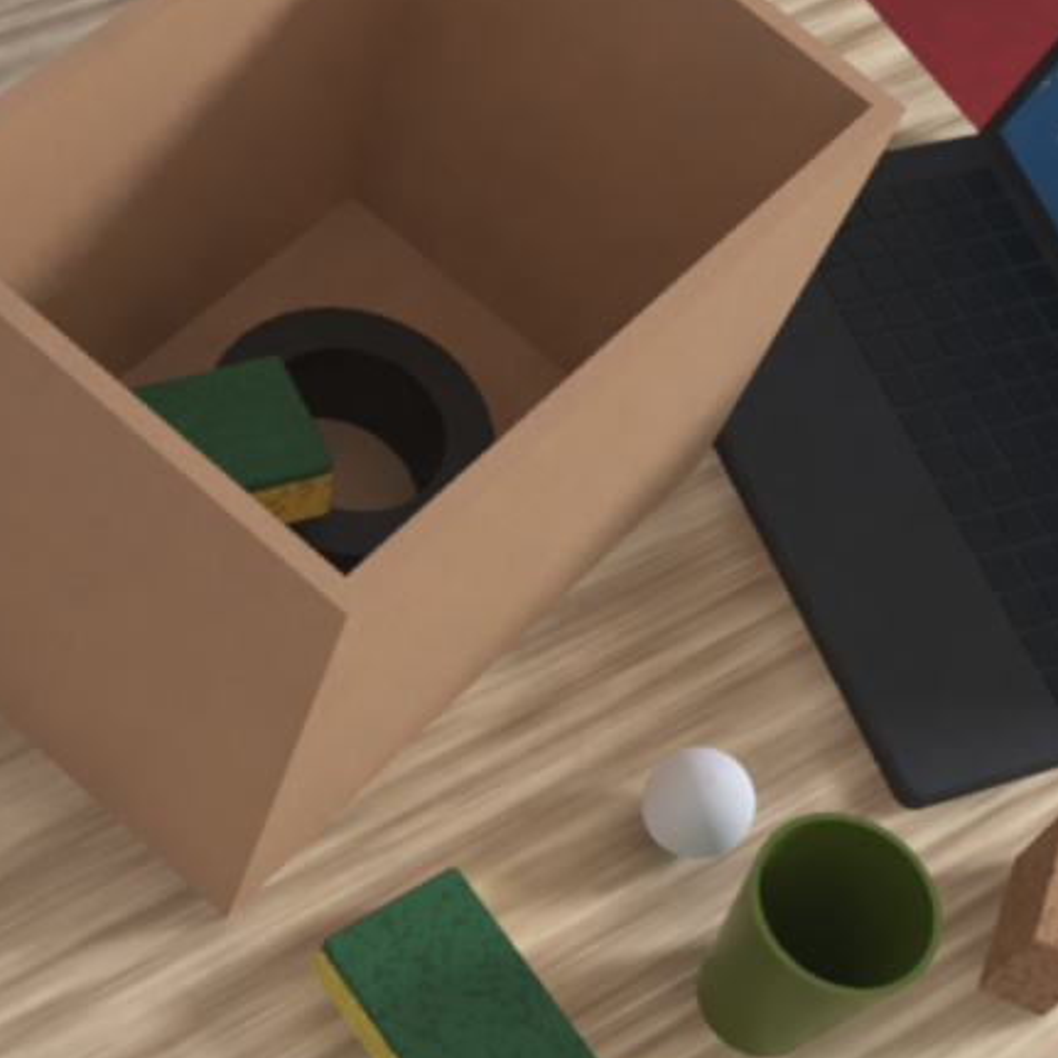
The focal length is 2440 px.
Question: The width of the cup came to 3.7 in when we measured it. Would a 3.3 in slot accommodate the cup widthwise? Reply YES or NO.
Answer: NO

